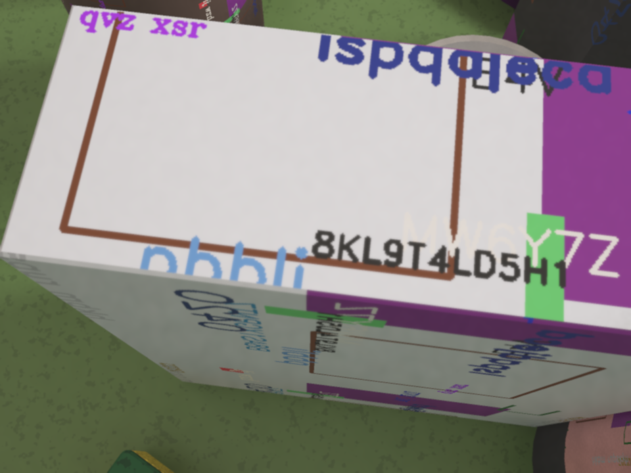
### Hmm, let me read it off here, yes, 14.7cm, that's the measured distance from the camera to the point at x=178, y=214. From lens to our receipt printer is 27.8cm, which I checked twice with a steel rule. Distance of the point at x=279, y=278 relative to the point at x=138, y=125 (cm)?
approx. 5cm

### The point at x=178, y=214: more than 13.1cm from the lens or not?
yes

